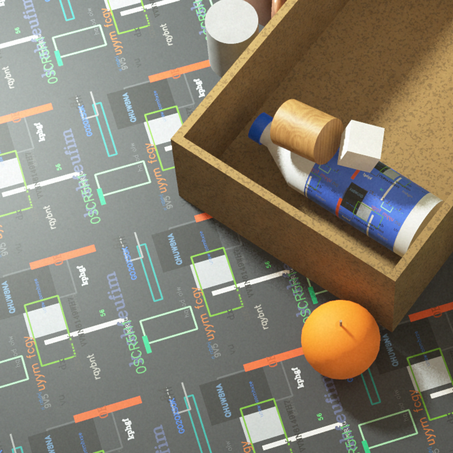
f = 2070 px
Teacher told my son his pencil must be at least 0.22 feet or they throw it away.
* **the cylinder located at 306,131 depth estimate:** 7 feet
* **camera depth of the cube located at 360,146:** 6 feet
